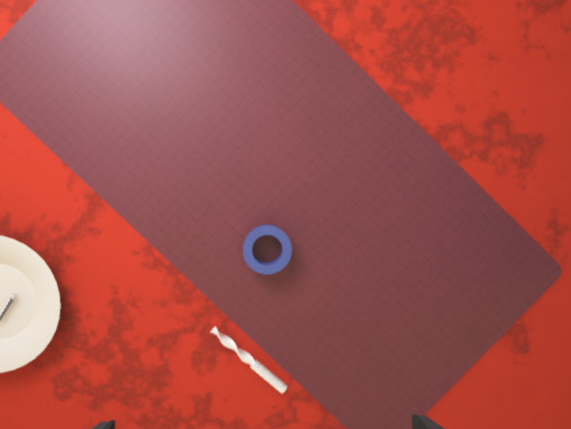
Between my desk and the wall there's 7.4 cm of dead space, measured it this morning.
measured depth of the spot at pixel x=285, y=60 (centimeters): 41.9
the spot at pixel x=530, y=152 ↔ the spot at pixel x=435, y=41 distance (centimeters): 16
